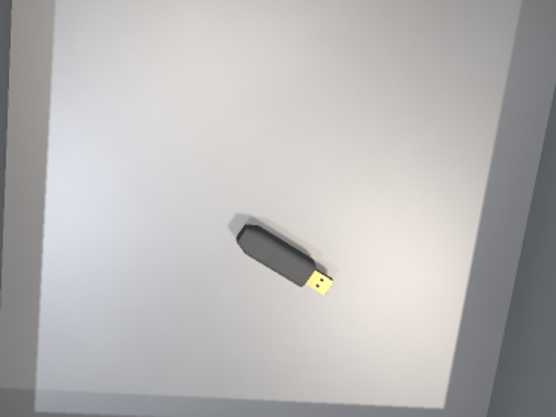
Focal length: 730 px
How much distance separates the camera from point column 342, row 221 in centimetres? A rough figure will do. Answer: 35
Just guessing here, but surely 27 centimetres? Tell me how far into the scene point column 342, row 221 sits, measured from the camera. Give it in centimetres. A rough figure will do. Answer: 35
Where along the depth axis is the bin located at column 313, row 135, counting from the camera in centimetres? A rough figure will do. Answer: 33
